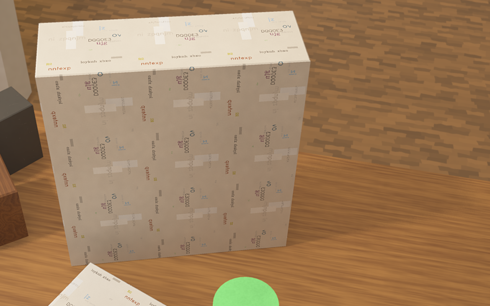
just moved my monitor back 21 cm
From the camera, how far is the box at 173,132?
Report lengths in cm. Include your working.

Actual span ≈ 18.4 cm
Edge pixels: (48, 145), (300, 132)
Apparent span = √((300 - 48)² + (145 - 132)²) = 252 px
Focal length ≈ 750 px
Distance from the camera = focal length × actual span / apparent span = 750 × 18.4 / 252 = 54.8 cm
